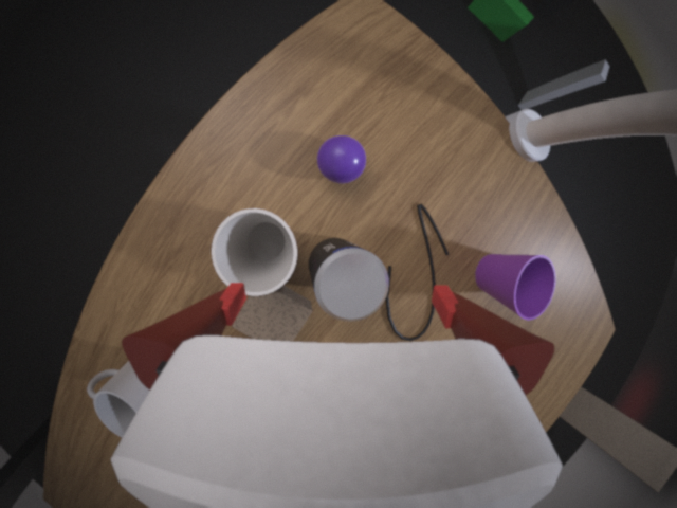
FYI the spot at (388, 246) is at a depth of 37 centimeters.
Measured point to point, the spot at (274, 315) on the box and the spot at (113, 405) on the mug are 27.7 centimeters apart.
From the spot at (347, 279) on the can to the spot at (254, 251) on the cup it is 15.3 centimeters.
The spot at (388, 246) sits 37 centimeters from the camera.
